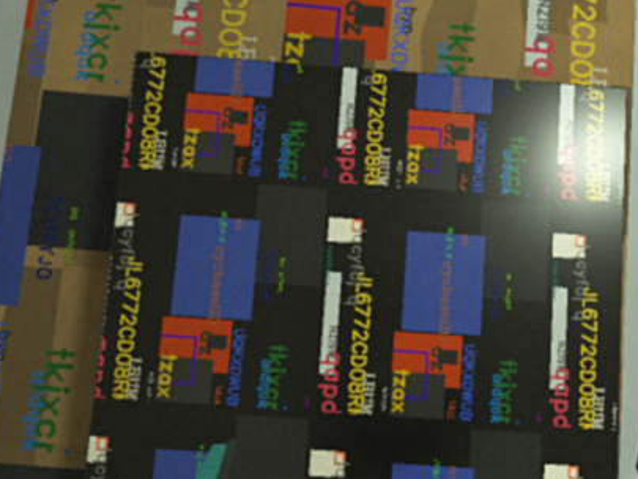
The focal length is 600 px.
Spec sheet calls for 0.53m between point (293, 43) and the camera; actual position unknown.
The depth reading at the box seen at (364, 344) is 0.246m.
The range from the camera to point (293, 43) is 0.31m.
